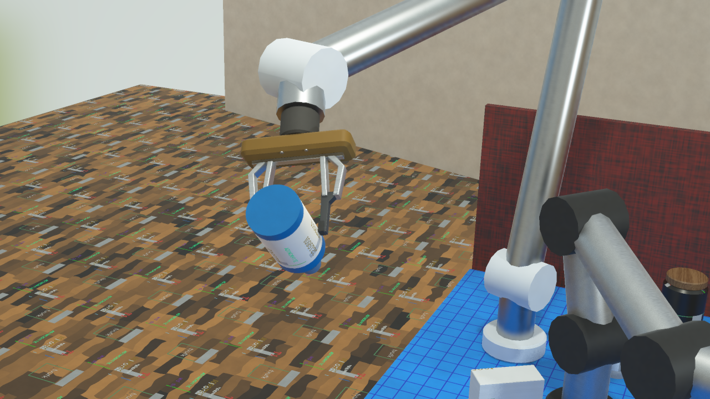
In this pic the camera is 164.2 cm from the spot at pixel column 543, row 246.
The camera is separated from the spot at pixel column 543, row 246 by 164.2 cm.
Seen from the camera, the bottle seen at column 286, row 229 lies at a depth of 112.1 cm.
